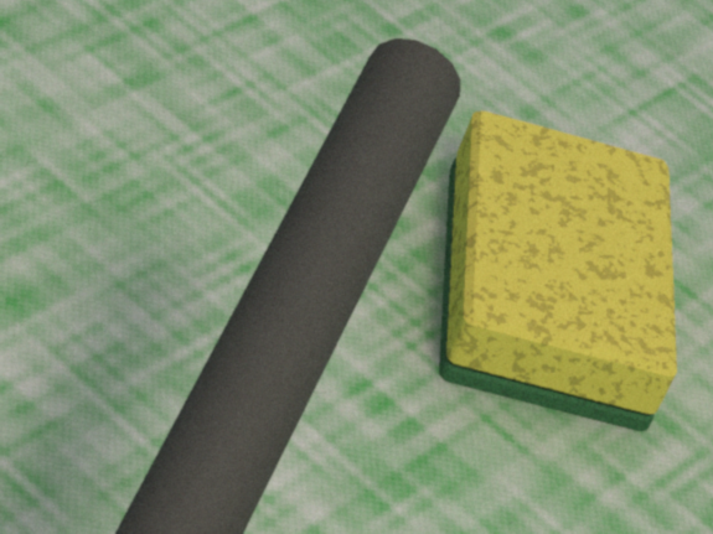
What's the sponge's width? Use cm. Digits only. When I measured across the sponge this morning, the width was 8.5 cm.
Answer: 8.5
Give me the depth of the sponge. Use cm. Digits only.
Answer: 99.2
